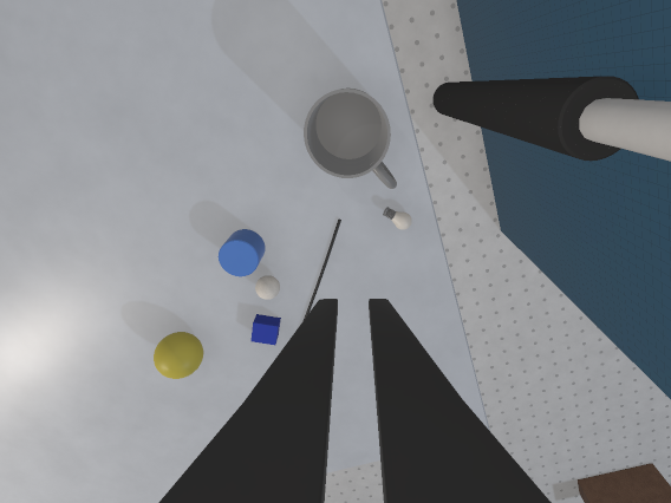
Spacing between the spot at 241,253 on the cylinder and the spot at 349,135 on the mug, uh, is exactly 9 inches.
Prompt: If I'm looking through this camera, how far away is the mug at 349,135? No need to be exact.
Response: The camera is 22 inches from the mug at 349,135.

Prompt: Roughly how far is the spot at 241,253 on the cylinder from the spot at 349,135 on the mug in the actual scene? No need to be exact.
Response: Straight line: 9 inches.

